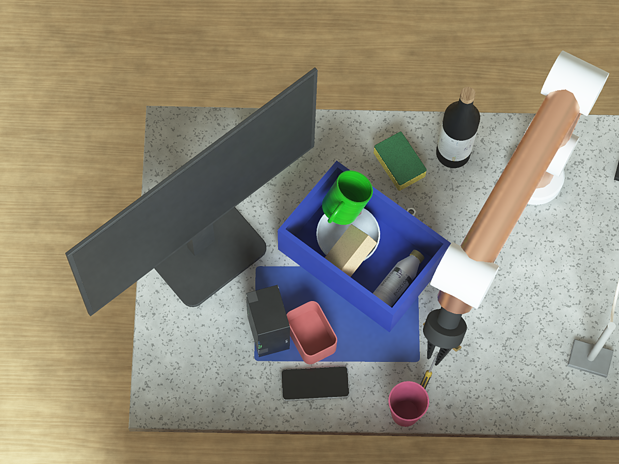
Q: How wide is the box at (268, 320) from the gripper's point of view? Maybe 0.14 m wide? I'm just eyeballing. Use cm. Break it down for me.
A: Distance ≈ 320.8 cm
Endpoints: (250, 325), (286, 315)
Apparent size = √((286 - 250)² + (325 - 315)²) = 37 px
Focal length ≈ 1590 px
Actual size = distance · apparent size / focal length = 320.8 · 37 / 1590 = 7.5 cm
